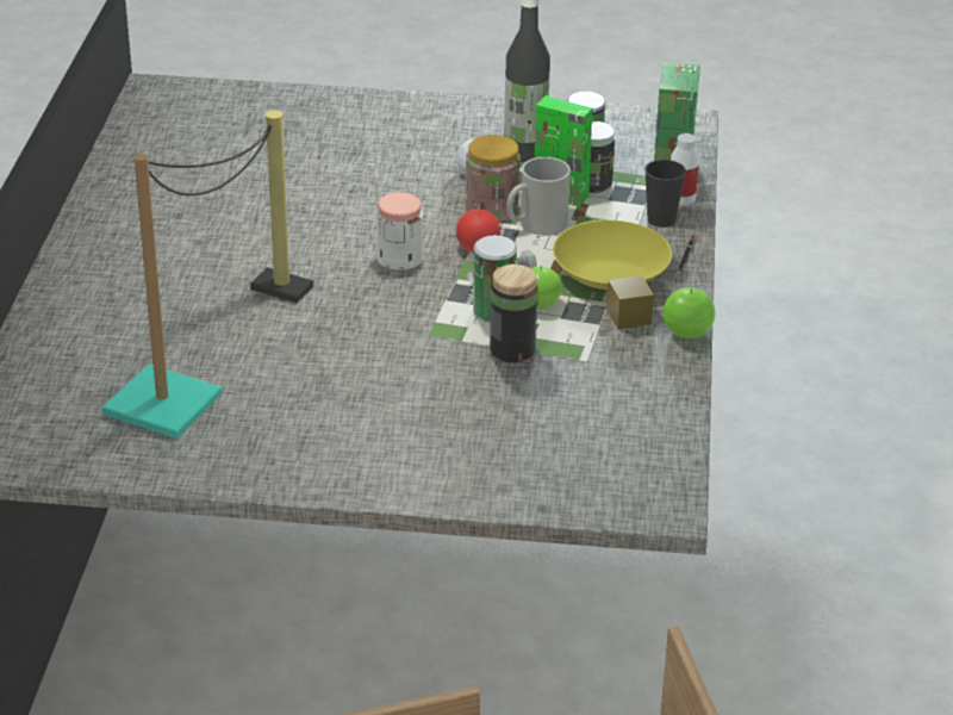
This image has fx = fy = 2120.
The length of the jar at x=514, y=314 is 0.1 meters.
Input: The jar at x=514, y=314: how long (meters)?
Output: 0.1
